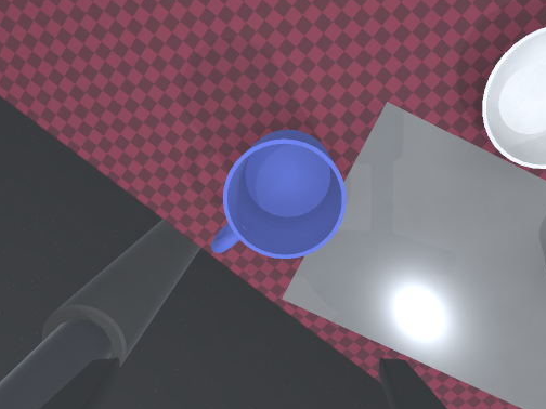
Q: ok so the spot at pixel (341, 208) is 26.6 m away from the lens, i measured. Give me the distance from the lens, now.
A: Roughly 26.6 centimeters. The 26.6 m figure must have the wrong number or unit.
